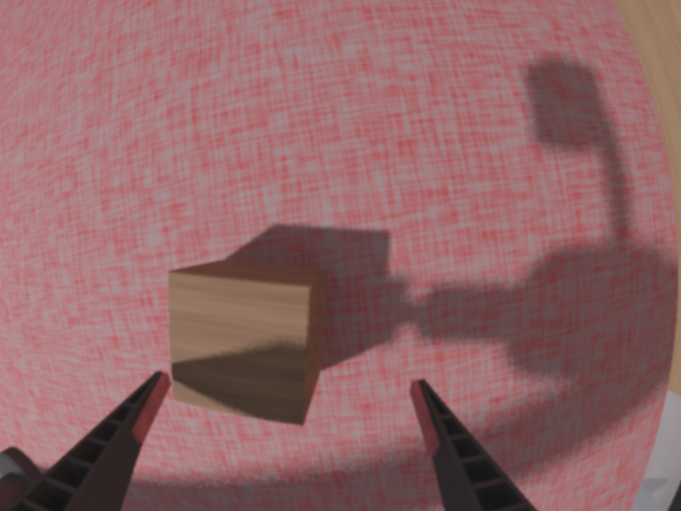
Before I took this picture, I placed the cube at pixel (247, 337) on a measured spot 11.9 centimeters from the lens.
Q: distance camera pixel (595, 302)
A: 16.4 centimeters
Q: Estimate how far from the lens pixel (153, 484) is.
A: 19.3 centimeters
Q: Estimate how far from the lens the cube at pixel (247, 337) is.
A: 11.9 centimeters
